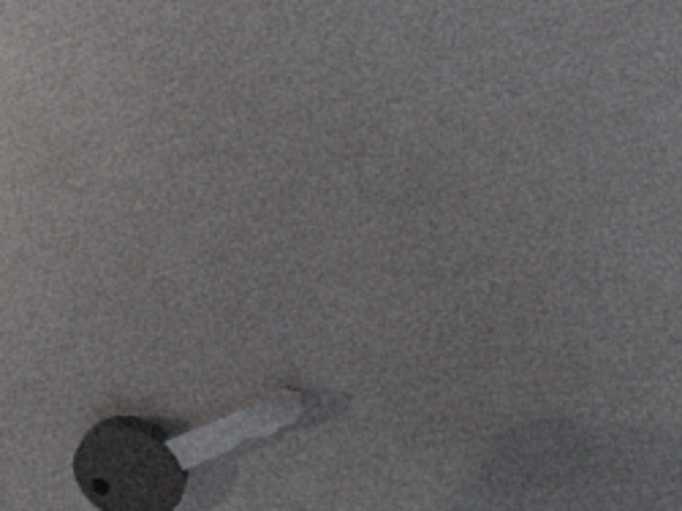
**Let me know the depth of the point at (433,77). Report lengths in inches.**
Roughly 4.1 in.

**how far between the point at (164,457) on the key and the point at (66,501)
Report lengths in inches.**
Roughly 1.1 in.

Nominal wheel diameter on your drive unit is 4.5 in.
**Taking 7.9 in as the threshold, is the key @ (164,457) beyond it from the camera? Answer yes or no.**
No.

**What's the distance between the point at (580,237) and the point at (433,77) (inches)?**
Roughly 1.3 in.

